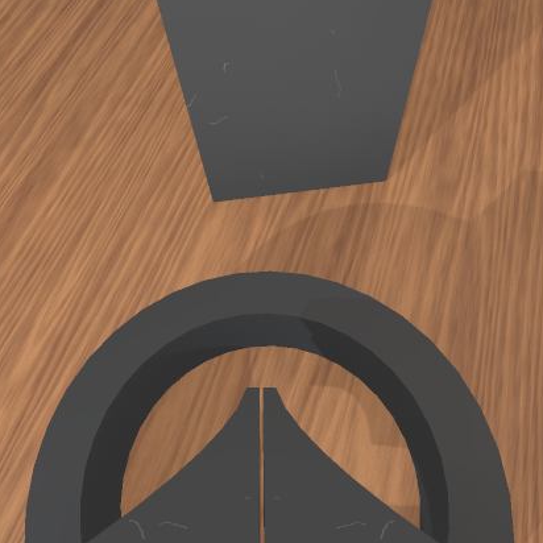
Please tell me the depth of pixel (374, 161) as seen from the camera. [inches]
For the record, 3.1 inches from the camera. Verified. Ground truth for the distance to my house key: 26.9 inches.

3.1

